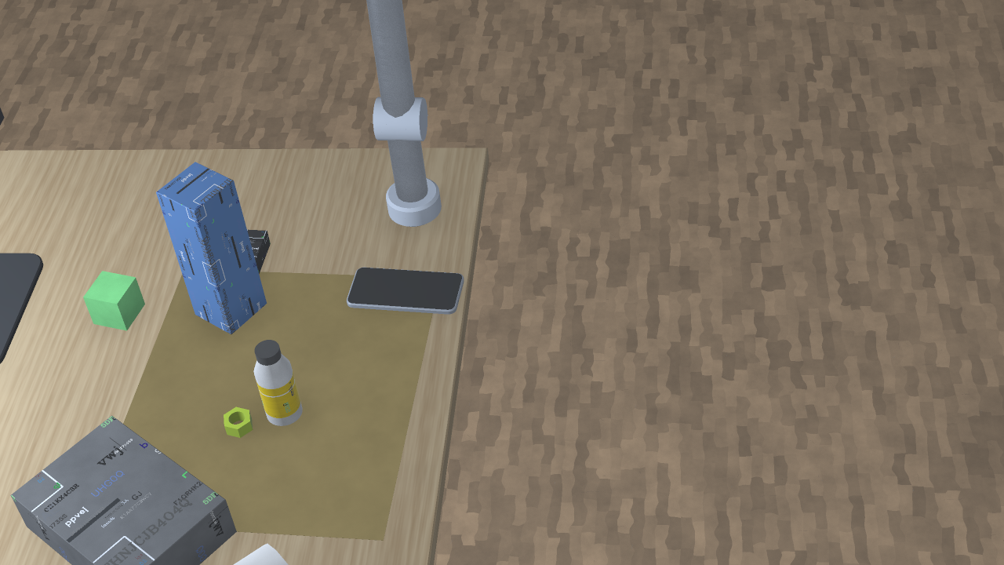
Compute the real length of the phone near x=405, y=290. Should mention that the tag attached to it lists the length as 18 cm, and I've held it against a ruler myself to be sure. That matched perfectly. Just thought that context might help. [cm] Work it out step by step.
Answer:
Actual span = 18.0 cm (given)
There's nothing to calculate: the length is 18.0 cm.
